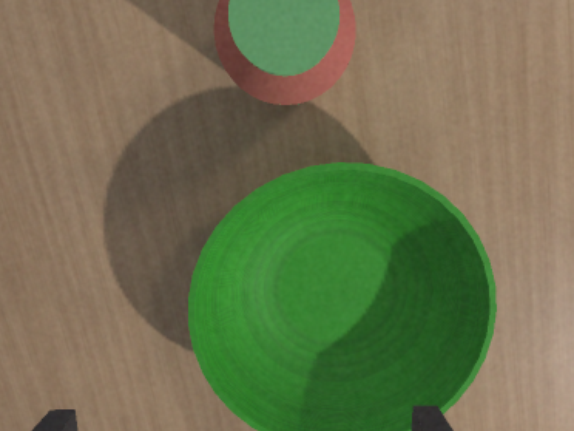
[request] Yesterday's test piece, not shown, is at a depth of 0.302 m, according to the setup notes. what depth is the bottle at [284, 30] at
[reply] The bottle at [284, 30] sits about 0.151 m away.
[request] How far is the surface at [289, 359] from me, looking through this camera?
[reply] Its depth is about 0.285 m.
